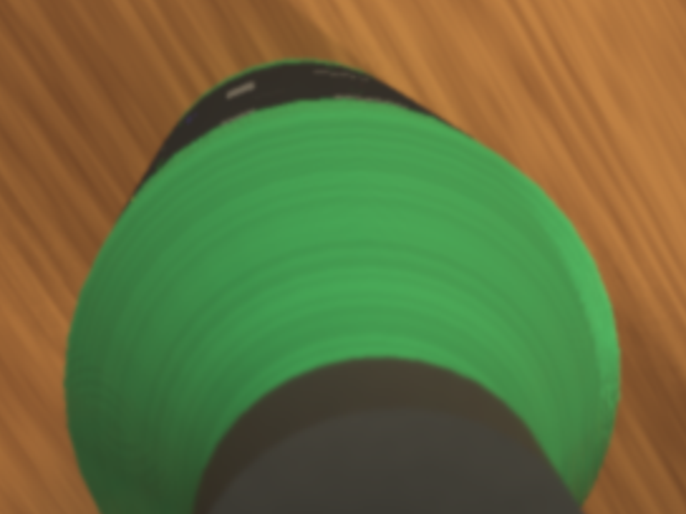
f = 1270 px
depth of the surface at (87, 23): 245 mm.
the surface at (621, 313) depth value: 264 mm.
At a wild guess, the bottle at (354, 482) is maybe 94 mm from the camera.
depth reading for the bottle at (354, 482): 88 mm.
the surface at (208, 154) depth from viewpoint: 133 mm.
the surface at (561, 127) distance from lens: 255 mm.
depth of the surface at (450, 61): 251 mm.
